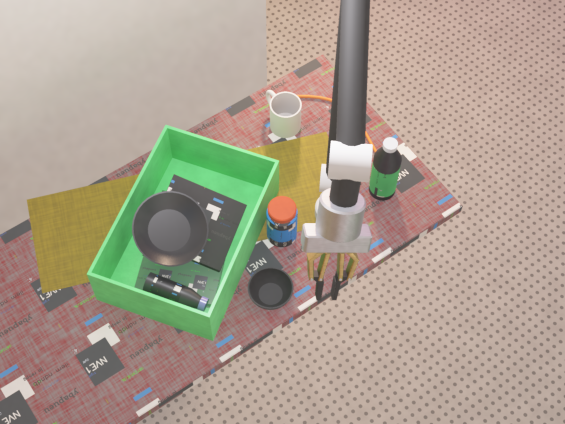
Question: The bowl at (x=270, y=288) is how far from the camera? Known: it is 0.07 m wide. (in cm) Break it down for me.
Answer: True span = 7.0 cm (given)
Endpoints: (247, 288), (293, 288)
Apparent span = 293 - 247 = 46 px
Focal length: about 950 px
Distance = focal length * true span / apparent span = 950 * 7.0 / 46 = 144.6 cm
